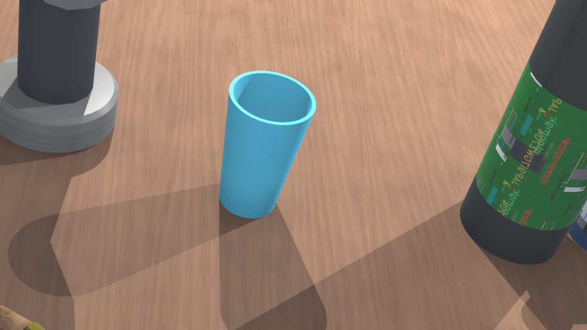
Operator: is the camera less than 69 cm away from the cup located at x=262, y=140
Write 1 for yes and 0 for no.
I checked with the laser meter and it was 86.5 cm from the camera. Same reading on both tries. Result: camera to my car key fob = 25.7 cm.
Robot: 0
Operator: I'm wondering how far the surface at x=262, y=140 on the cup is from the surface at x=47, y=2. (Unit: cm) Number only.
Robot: 23.9
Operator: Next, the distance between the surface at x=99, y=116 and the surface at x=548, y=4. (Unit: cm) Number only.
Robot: 86.1
